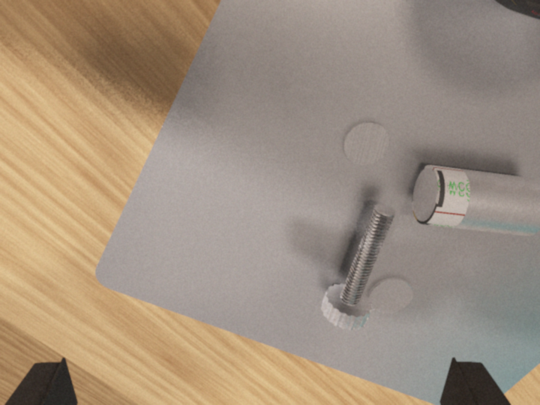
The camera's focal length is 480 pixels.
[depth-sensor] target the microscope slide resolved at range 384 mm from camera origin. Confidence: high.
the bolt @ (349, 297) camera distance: 232 mm
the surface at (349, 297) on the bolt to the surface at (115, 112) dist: 136 mm
